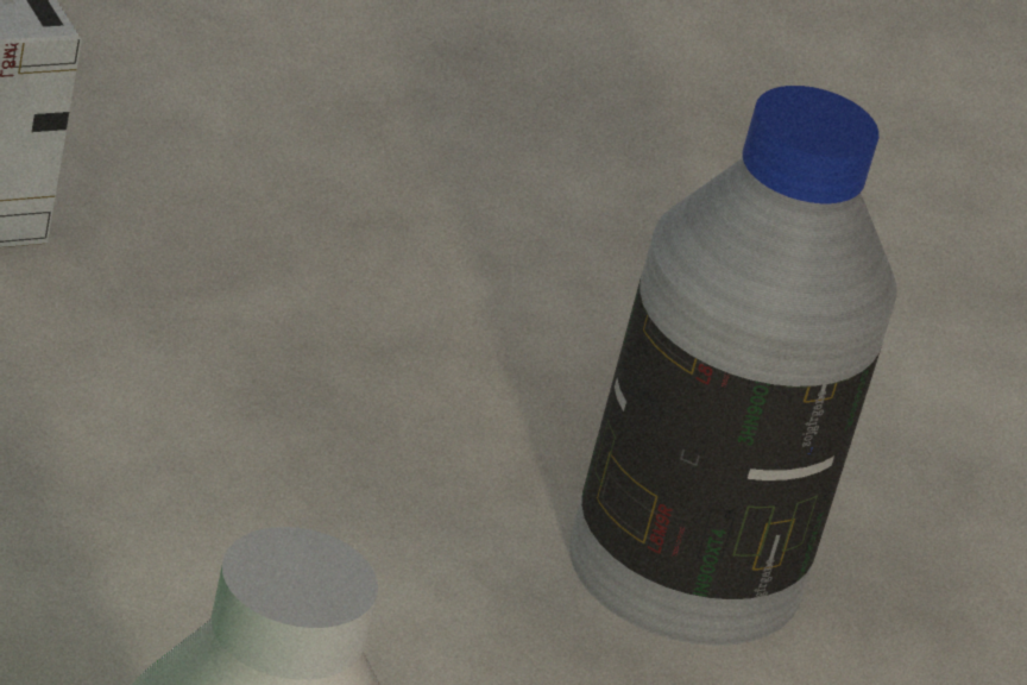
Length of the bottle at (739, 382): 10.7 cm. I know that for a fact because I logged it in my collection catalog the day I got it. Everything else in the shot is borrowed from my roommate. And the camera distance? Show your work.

Actual span ≈ 10.7 cm (as stated)
Edge pixels: (661, 635), (828, 90)
Span in pixels = √((828 − 661)² + (635 − 90)²) = 570 px
Focal length ≈ 4160 px
Depth = focal length × actual span / span in pixels = 4160 × 10.7 / 570 = 78.1 cm
